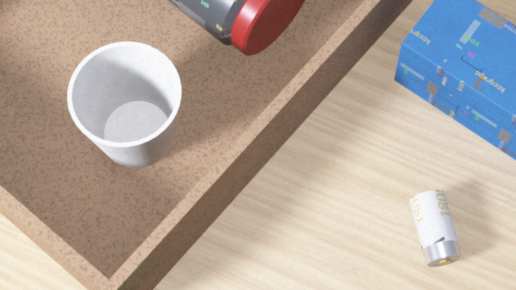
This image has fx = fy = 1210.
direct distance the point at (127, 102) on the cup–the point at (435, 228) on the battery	250 mm
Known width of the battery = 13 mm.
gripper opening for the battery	13 mm
